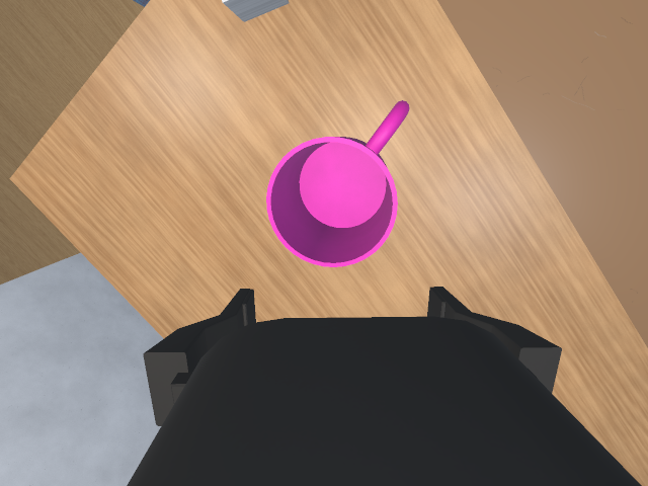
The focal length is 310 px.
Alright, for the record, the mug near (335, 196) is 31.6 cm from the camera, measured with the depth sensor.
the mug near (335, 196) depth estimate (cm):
31.6
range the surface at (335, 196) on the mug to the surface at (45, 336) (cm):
55.2
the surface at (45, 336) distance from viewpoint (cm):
51.9
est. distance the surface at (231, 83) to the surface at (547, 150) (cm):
29.7
